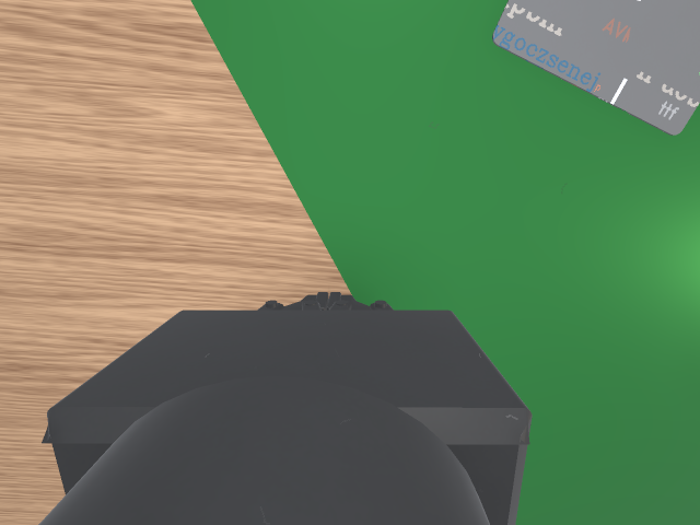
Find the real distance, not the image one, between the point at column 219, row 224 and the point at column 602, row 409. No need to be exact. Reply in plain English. The vector from the point at column 219, row 224 to the point at column 602, row 409 has a length of 8 in.
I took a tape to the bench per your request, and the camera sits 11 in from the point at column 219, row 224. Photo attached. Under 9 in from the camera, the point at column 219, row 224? No.
